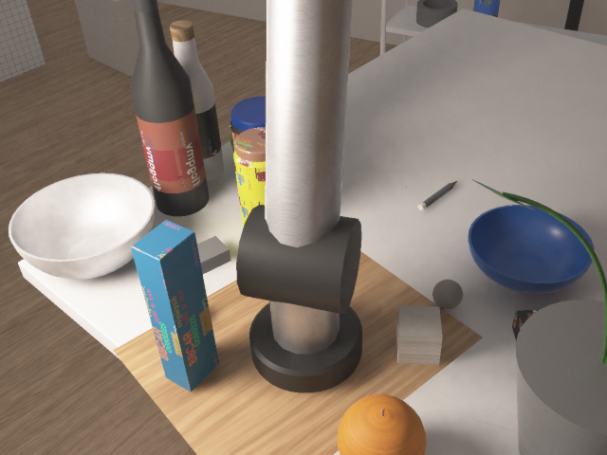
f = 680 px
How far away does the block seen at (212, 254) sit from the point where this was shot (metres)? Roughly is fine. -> 0.86 m.
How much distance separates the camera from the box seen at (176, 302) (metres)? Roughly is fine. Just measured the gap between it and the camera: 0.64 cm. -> That 0.64 cm doesn't fit this picture. I'd estimate 0.64 m.
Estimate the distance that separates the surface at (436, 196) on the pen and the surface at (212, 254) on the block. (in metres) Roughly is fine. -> 0.32 m.
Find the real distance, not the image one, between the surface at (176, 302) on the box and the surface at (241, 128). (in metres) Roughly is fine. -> 0.33 m.
